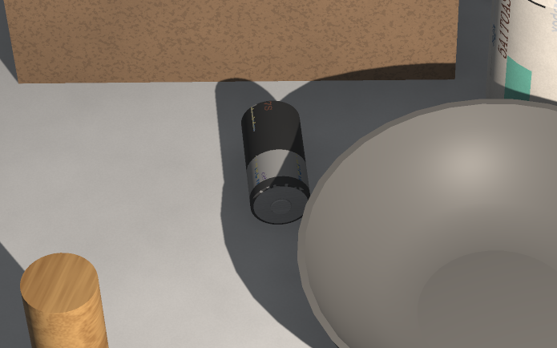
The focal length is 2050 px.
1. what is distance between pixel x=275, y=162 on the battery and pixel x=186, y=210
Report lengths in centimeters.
4.7 cm
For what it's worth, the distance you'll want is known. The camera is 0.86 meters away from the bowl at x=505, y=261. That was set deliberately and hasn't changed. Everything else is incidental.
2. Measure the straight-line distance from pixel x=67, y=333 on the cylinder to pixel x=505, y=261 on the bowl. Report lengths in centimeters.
19.5 cm
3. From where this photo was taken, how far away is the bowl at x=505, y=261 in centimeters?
86 cm
